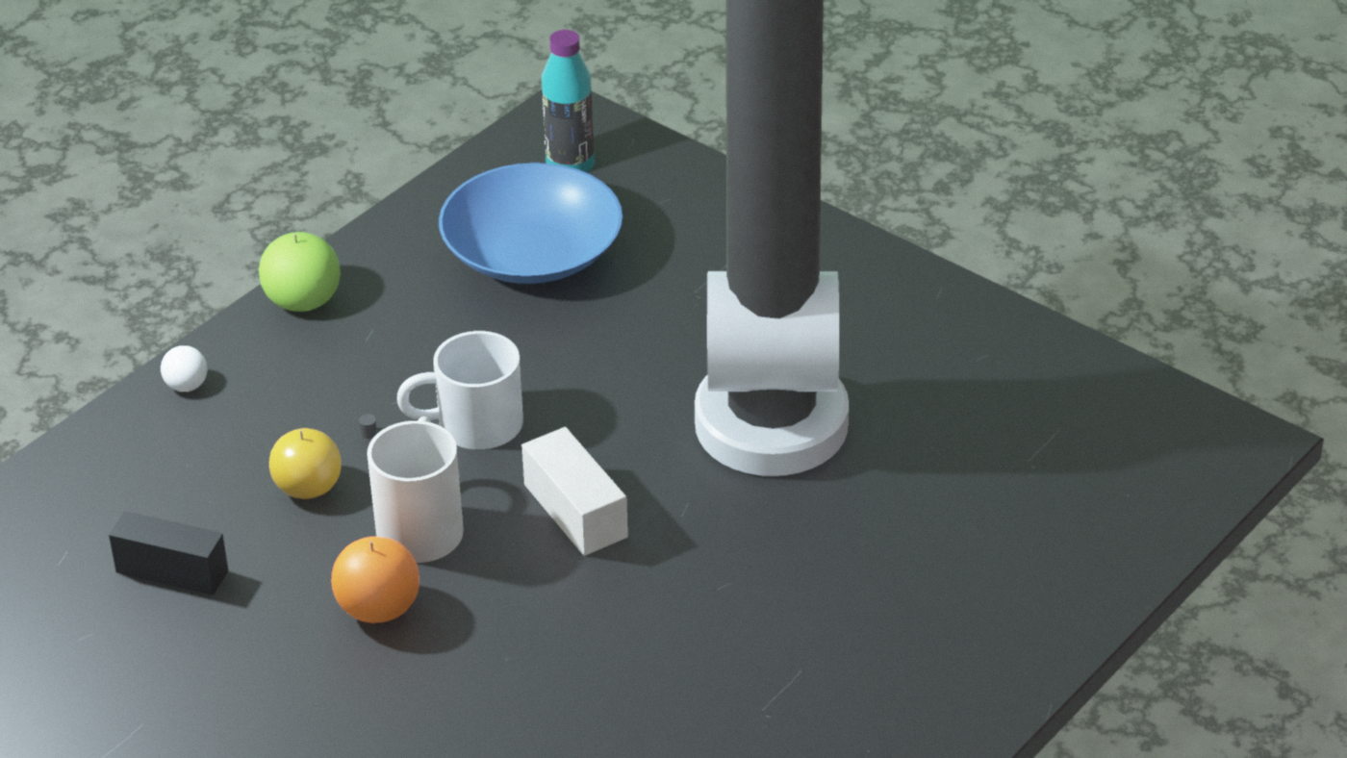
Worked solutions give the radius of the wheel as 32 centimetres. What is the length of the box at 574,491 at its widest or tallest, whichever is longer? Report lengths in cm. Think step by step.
Depth: about 263.3 cm
Opposite edges: (533, 440), (617, 541)
Size in the image = sqrt((617 - 533)^2 + (541 - 440)^2) = 131 px
Focal length: about 2960 px
True size = depth * size in the image / focal length = 263.3 * 131 / 2960 = 11.7 cm
